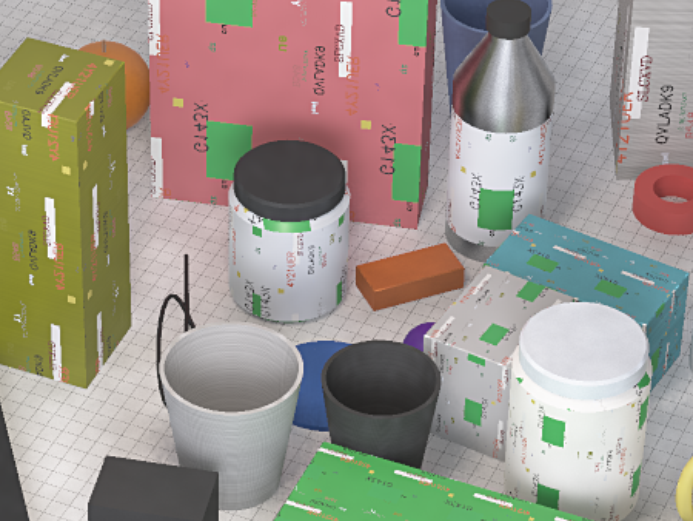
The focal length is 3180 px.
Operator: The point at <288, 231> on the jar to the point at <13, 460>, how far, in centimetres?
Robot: 24
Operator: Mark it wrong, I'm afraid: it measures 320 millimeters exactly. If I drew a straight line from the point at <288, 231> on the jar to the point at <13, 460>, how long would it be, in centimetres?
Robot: 32
